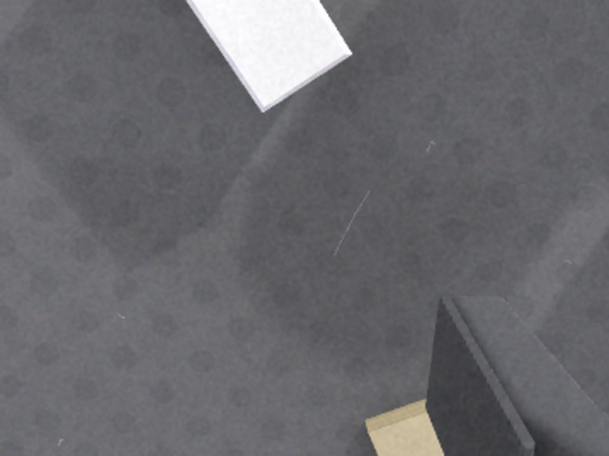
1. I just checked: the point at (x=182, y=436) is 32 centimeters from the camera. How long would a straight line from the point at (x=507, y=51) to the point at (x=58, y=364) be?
The point at (x=507, y=51) and the point at (x=58, y=364) are 21.4 centimeters apart.
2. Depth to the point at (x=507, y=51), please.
The distance between the lens and the point at (x=507, y=51) is 26.9 centimeters.
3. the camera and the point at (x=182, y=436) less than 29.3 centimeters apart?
no
